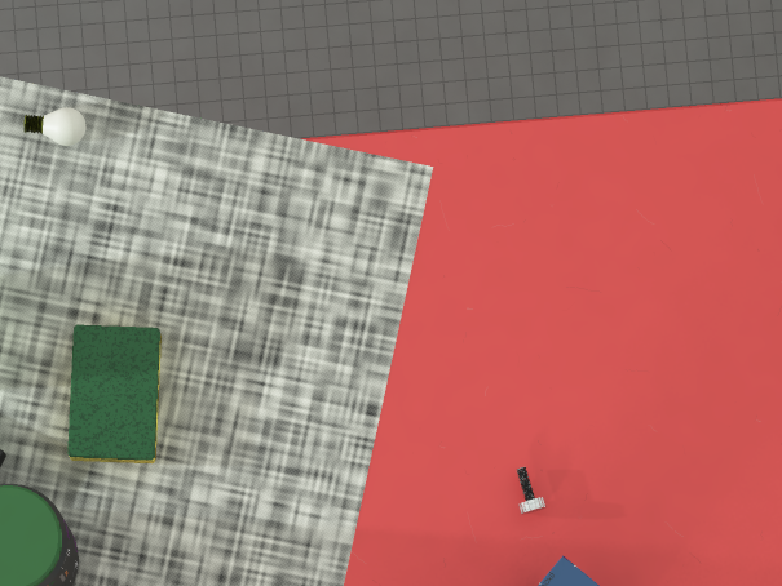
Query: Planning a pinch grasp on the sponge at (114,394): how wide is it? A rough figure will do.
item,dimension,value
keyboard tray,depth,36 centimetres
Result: 6 centimetres
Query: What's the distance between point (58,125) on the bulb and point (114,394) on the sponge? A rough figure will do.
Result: 20 centimetres
